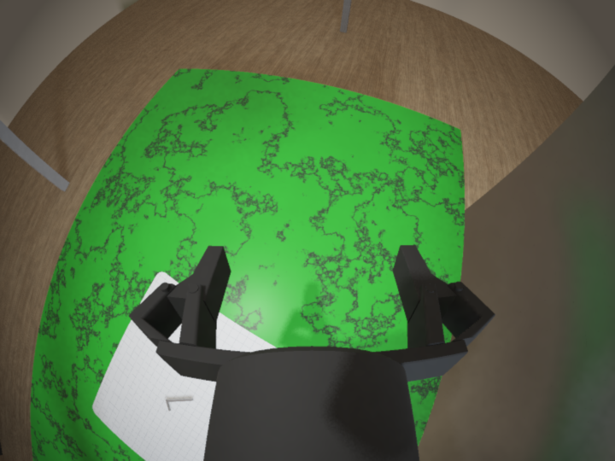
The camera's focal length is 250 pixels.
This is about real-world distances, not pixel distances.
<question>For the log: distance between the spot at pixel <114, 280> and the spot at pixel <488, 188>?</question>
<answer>1709 mm</answer>
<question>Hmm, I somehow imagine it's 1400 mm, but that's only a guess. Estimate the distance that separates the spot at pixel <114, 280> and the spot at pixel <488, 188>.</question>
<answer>1709 mm</answer>
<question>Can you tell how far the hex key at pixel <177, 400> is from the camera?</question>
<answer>246 mm</answer>
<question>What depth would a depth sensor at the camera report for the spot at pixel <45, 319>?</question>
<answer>260 mm</answer>
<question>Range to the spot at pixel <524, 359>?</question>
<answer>282 mm</answer>
